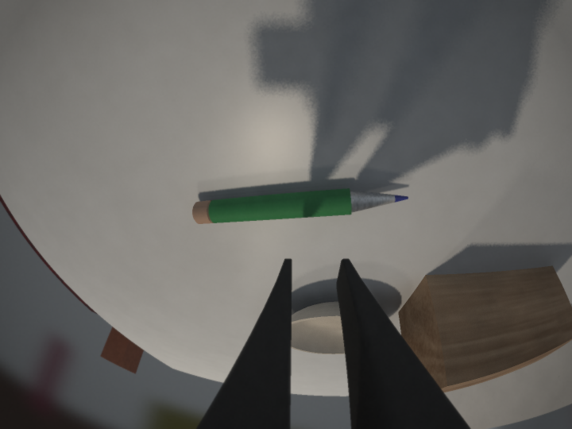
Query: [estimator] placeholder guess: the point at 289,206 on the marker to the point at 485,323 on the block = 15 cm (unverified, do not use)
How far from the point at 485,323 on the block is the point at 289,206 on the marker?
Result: 15.1 cm
